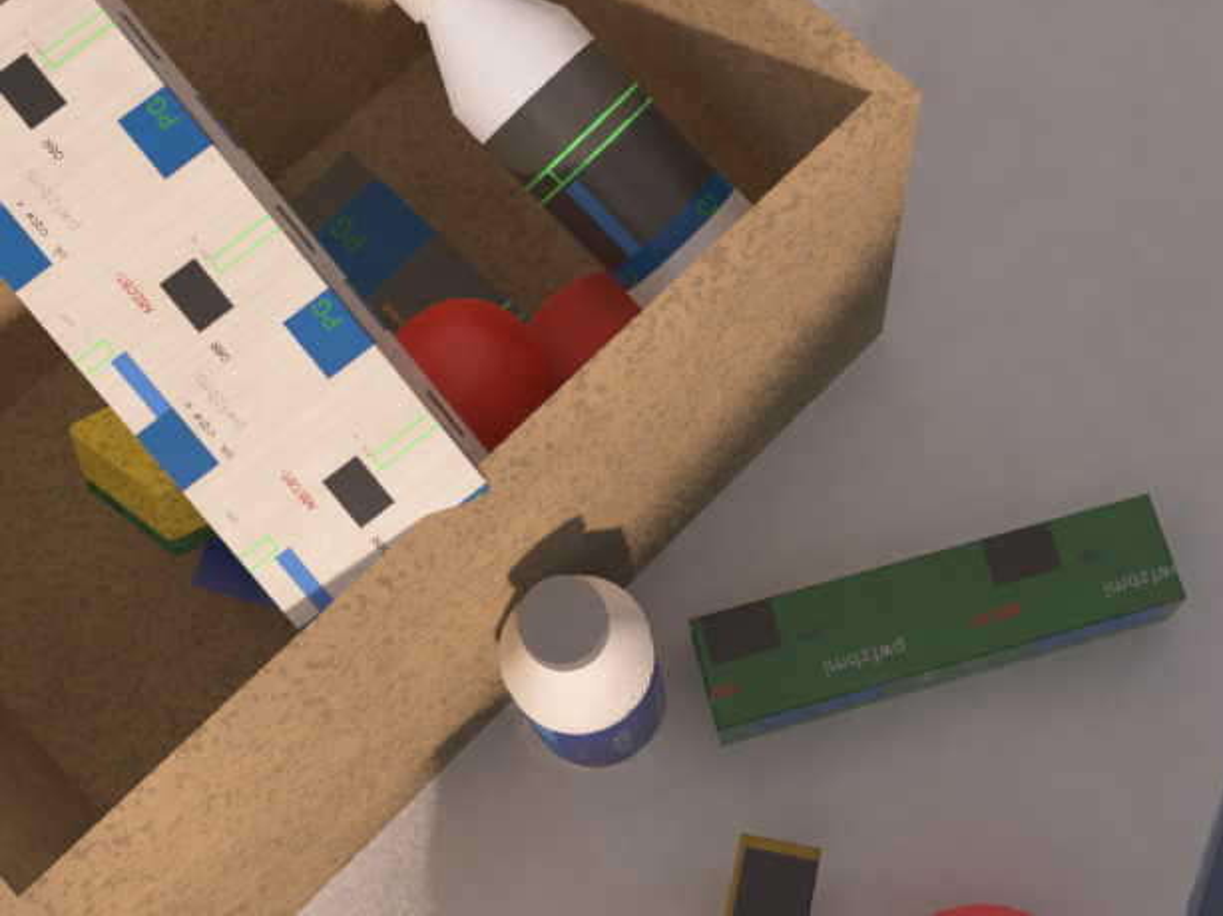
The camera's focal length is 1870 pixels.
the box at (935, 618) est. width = 5.1 centimeters
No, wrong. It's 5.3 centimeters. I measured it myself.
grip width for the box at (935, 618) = 5.3 centimeters
